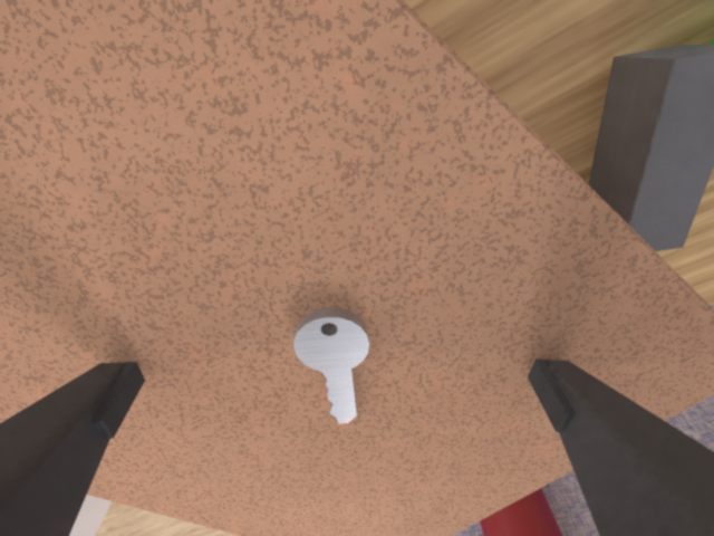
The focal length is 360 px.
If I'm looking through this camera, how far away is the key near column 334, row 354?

That's 88 millimeters.

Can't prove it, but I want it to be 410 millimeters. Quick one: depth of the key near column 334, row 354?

88 millimeters or so.

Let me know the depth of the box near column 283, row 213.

72 millimeters from the camera.

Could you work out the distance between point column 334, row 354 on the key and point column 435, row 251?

Around 35 millimeters.

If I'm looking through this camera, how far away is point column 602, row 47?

143 millimeters or so.

